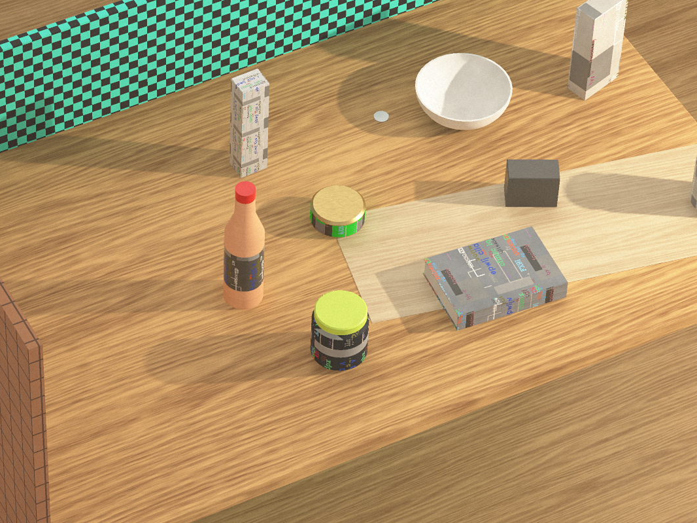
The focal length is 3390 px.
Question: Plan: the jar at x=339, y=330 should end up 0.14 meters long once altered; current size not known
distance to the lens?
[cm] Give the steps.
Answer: Actual size ≈ 11.7 cm
Edges: (338, 370), (341, 291)
Size in the image = √((341 − 338)² + (370 − 291)²) = 79 px
Distance = focal length × actual size / size in the image = 3390 × 11.7 / 79 = 502.1 cm
